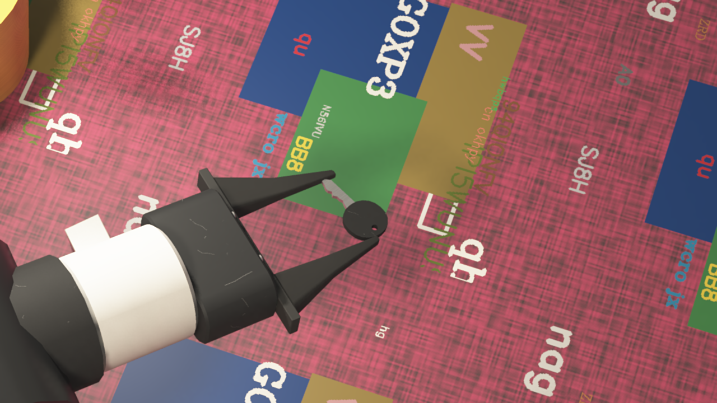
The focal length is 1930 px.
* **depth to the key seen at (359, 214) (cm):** 117.5
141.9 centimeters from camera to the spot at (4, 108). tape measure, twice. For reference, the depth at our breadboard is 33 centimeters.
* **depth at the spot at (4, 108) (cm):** 141.9
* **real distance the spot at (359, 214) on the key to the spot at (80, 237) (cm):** 26.2
